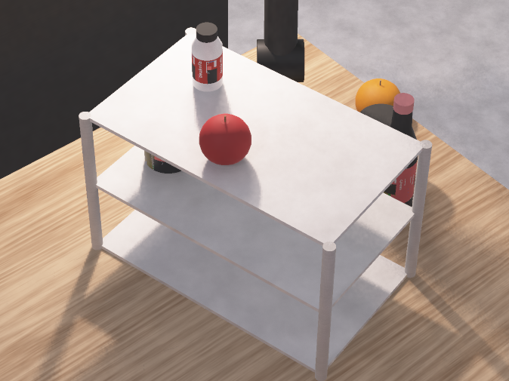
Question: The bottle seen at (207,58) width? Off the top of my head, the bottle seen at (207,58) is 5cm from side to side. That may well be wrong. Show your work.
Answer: Depth ≈ 195.2 cm
Opposite edges: (192, 57), (222, 57)
Span in the image = 222 - 192 = 30 px
Focal length ≈ 1380 px
True span = depth × span in the image / focal length = 195.2 × 30 / 1380 = 4.2 cm
